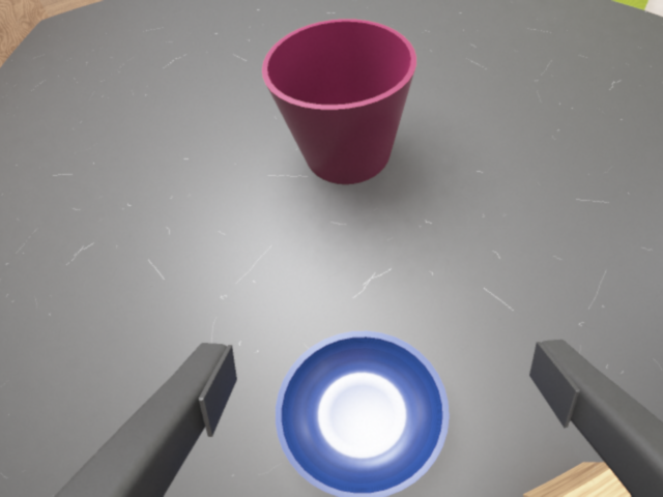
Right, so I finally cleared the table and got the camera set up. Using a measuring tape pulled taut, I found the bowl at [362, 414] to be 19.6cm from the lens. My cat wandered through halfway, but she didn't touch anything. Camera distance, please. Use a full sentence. The range from the camera to the bowl at [362, 414] is 19.6cm.
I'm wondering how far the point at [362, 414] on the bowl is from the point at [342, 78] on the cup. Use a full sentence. The point at [342, 78] on the cup and the point at [362, 414] on the bowl are 21.1cm apart.
